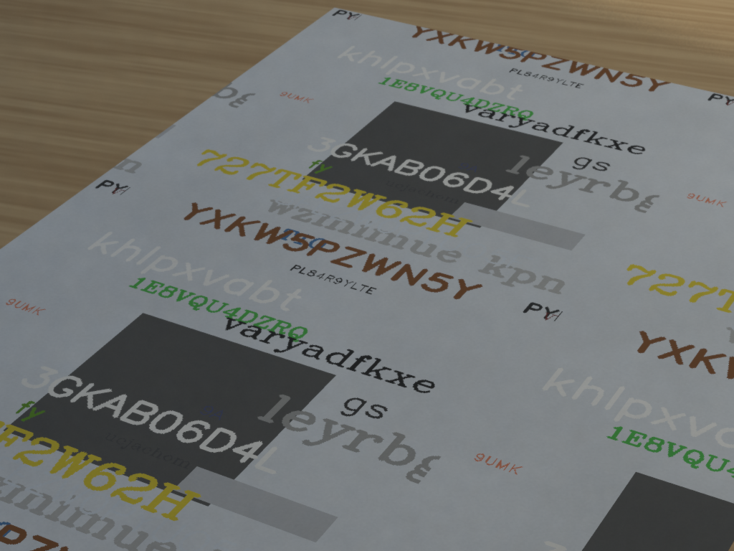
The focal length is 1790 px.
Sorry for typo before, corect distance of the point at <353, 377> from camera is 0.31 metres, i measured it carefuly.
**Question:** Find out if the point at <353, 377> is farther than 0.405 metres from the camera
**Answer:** Nope

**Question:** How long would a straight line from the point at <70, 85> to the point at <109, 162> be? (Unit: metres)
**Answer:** I get 0.039 metres.

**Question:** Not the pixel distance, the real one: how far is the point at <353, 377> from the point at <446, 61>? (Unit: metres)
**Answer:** 0.127 metres

